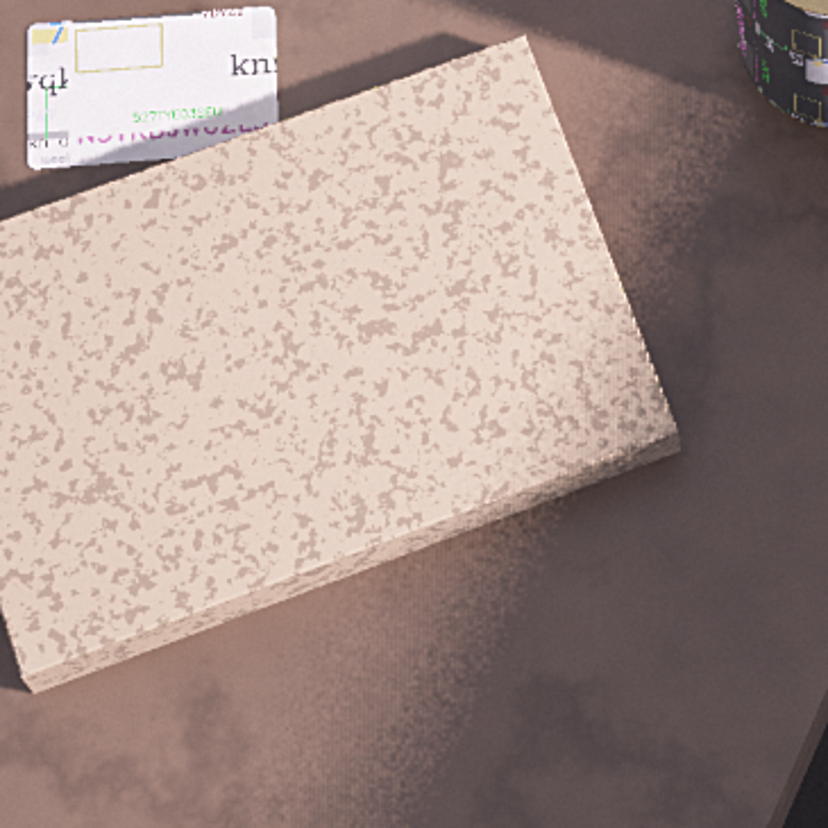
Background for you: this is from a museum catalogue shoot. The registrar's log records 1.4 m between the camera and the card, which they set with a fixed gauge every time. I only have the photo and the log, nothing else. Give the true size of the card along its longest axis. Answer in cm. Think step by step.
Distance from the camera = 140.0 cm, as given
Edges: (28, 97), (274, 78)
Size in the image = √((274 - 28)² + (97 - 78)²) = 247 px
Focal length ≈ 3980 px
Real size = distance from the camera · size in the image / focal length = 140.0 · 247 / 3980 = 8.7 cm
